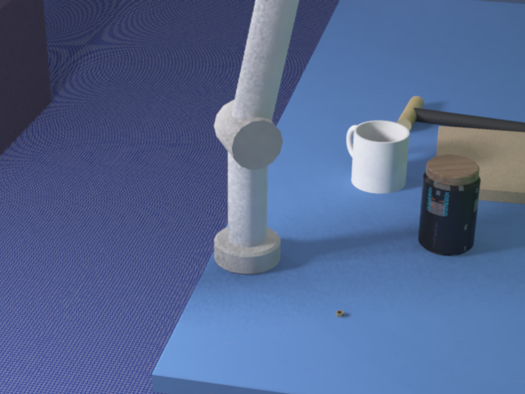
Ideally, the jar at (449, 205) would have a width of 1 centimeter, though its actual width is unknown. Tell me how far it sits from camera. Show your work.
Physical size ≈ 7.9 cm
Endpoints: (421, 203), (477, 207)
Apparent size = sqrt((477 - 421)^2 + (207 - 203)^2) = 56 px
Focal length ≈ 1190 px
Distance = focal length * physical size / apparent size = 1190 * 7.9 / 56 = 167.9 cm
